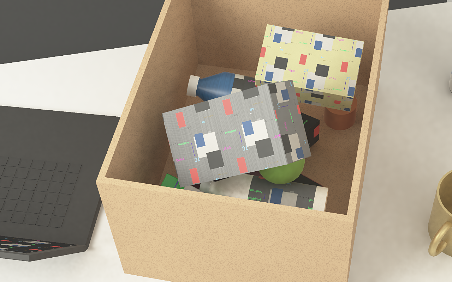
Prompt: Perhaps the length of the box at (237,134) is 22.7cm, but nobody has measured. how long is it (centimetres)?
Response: 17cm

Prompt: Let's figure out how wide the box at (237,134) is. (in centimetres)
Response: 9.6cm

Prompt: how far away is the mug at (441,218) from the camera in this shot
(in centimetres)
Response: 111.7cm

